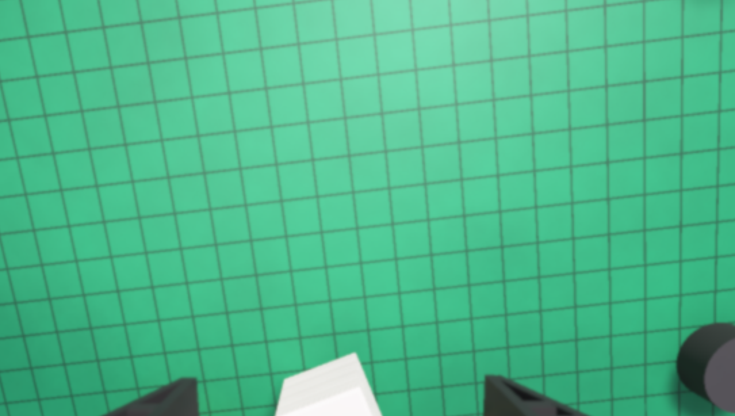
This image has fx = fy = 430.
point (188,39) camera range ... 23.6 centimeters.
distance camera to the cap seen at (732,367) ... 25 centimeters.
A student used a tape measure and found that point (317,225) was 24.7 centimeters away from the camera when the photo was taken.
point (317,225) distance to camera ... 24.7 centimeters.
